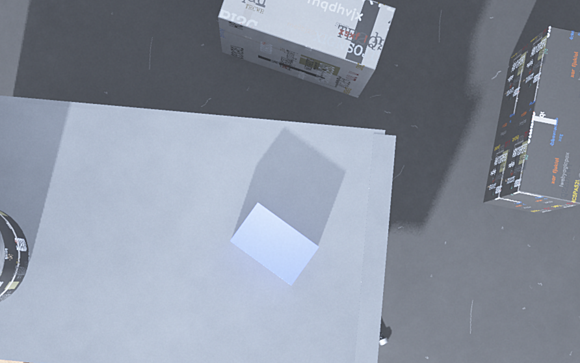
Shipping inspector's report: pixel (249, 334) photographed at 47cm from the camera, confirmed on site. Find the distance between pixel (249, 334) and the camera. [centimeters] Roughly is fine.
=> That's 47cm.
